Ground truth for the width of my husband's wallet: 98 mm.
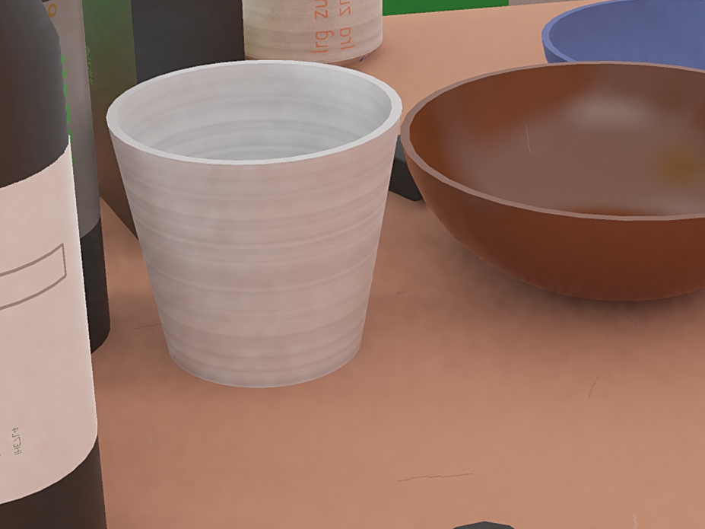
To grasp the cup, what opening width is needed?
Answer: Around 75 mm
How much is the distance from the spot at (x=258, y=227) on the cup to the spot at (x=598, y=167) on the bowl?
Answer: Around 189 mm
